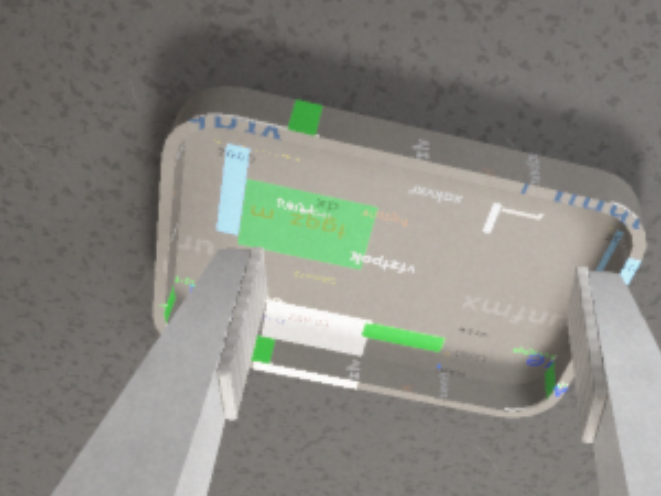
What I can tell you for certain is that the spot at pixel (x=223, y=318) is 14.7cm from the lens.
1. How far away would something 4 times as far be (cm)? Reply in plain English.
That would be 58.8cm.
